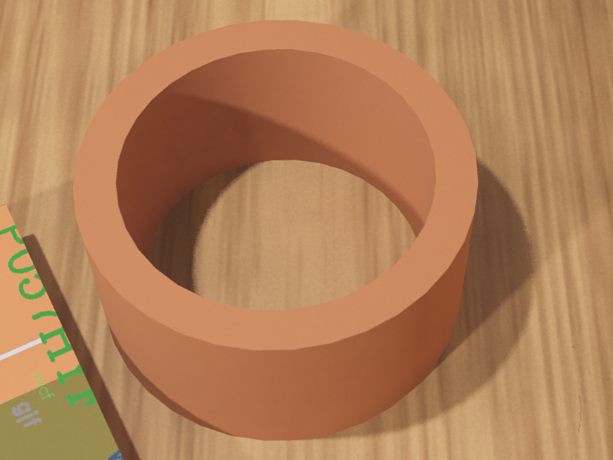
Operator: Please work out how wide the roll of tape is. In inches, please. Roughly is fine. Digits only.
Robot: 4
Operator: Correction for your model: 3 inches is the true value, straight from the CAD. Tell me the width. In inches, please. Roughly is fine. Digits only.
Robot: 3
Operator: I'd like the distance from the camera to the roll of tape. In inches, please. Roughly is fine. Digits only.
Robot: 11
